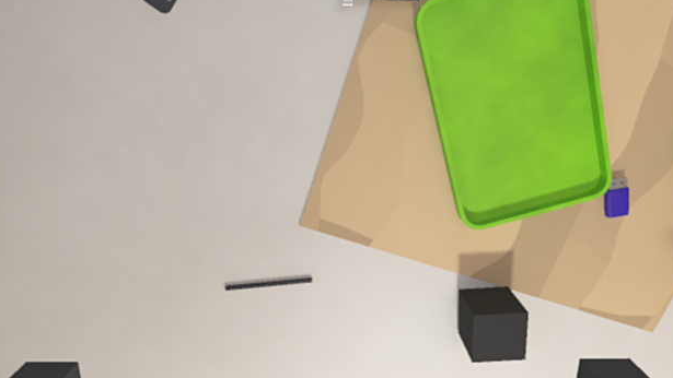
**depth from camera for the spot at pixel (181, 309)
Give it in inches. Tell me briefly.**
Approximately 16 inches.

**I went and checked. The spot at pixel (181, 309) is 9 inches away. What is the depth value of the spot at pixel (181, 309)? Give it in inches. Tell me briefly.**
The camera is 9 inches from the spot at pixel (181, 309).

